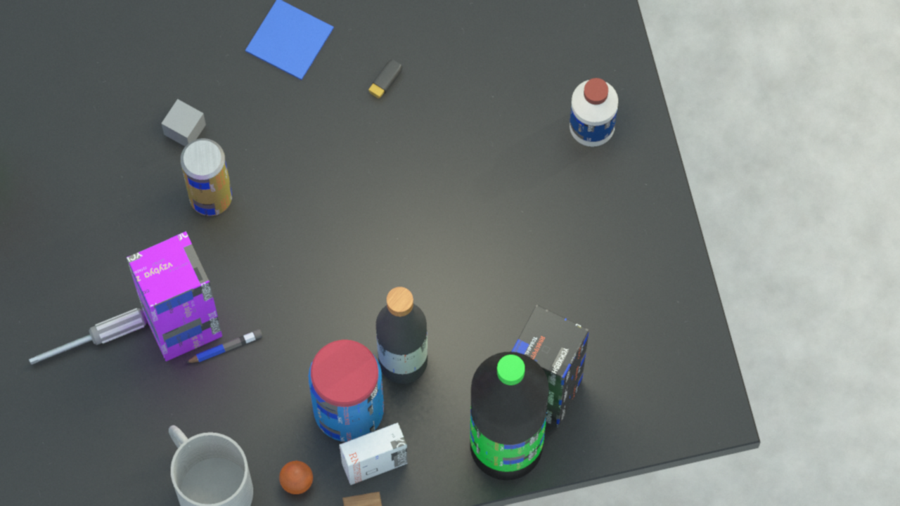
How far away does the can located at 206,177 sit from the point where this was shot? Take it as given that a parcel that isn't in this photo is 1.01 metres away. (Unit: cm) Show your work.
Real size ≈ 5.1 cm
Opposite edges: (185, 181), (227, 173)
Size in pixels = √((227 - 185)² + (181 - 173)²) = 43 px
Focal length ≈ 2980 px
Distance from the camera = focal length × real size / size in pixels = 2980 × 5.1 / 43 = 353.4 cm
